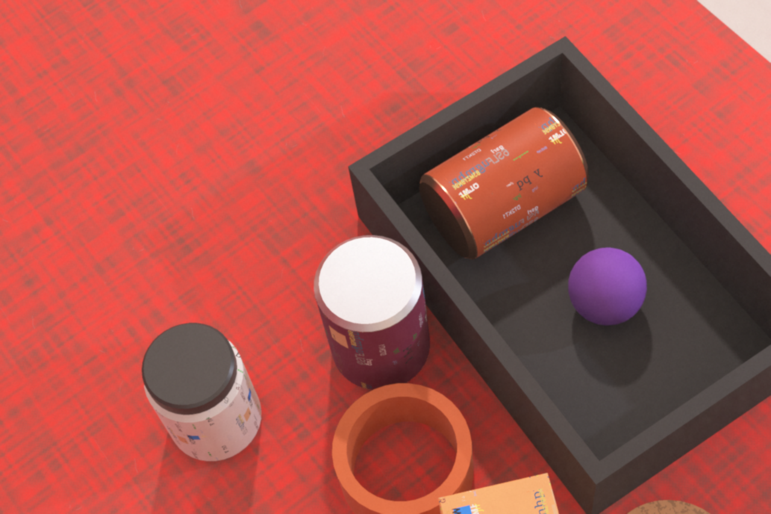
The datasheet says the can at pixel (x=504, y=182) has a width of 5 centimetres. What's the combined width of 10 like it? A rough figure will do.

50 centimetres.

